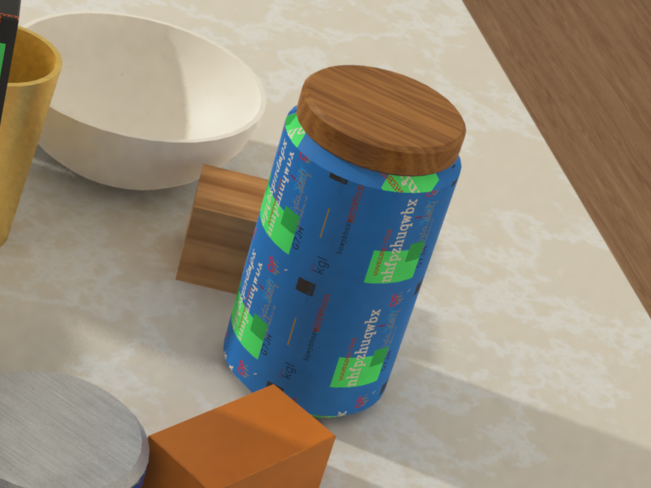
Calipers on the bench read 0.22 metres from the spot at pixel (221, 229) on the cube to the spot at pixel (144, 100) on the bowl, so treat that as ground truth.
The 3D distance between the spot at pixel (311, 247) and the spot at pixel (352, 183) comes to 0.05 metres.
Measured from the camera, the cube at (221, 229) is 1.11 metres away.
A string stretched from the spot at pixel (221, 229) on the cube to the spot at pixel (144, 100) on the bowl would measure 0.22 metres.
